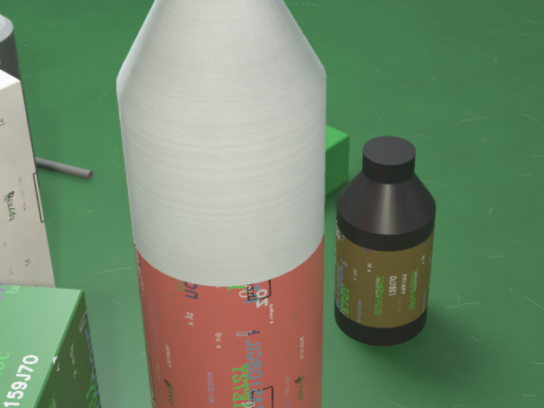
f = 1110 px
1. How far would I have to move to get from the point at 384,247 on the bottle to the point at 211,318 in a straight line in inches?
About 6.5 in apart.
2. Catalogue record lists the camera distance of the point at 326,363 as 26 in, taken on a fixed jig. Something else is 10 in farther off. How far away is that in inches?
That would be 36 in.
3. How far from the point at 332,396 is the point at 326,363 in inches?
1.1 in
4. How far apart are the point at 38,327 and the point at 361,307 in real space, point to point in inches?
It comes to 9.9 in.
